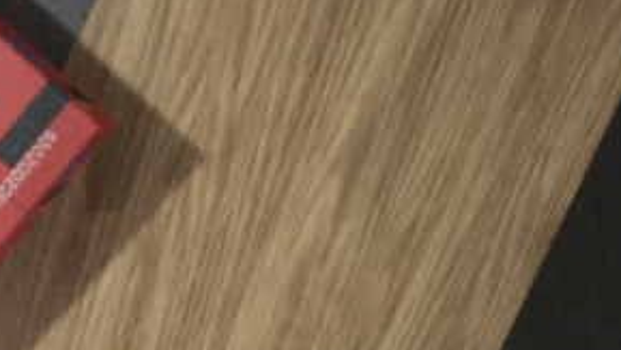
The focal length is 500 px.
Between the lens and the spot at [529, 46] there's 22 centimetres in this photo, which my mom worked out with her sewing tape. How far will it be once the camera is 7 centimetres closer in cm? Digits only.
15

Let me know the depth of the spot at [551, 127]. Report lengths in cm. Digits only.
22.7

